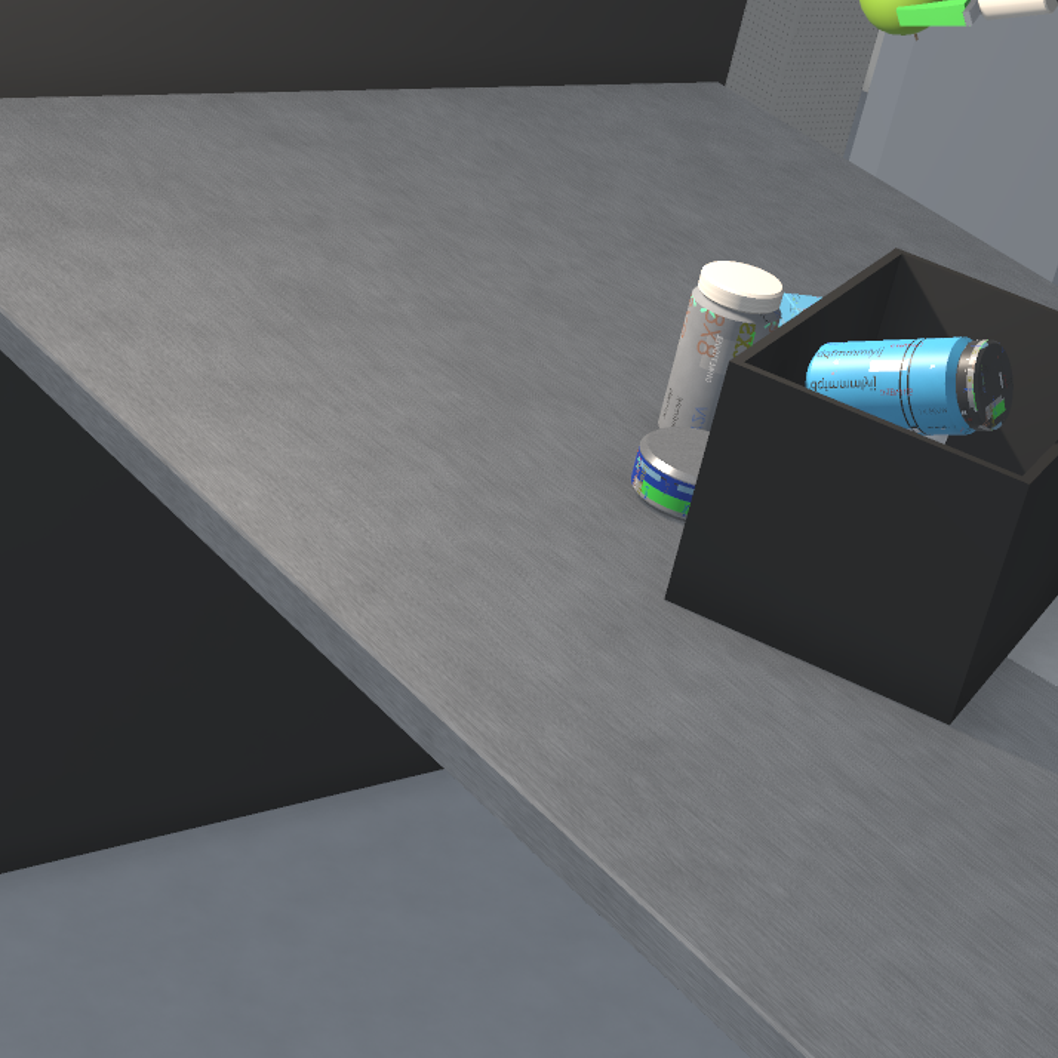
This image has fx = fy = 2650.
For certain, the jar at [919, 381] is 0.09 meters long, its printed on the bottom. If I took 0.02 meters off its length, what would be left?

0.07 meters

